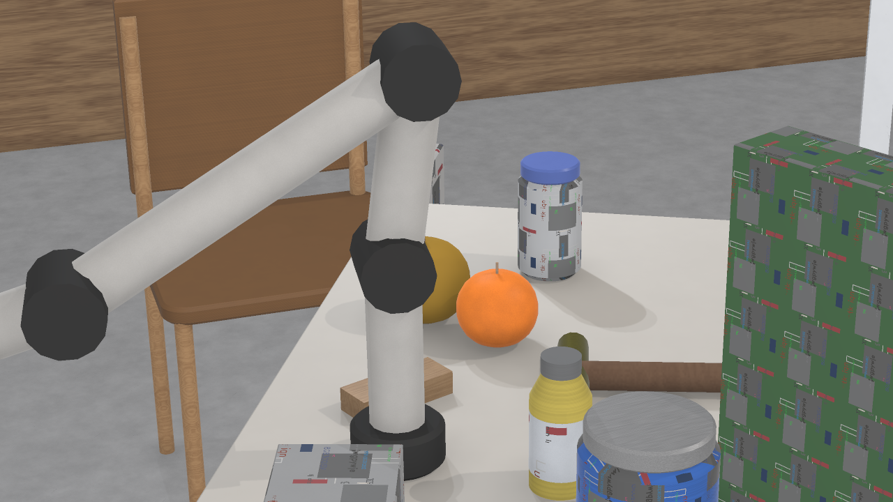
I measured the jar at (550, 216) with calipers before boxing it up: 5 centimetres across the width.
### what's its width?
5 centimetres.

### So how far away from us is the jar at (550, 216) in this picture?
~131 centimetres.

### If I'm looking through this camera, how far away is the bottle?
~101 centimetres.

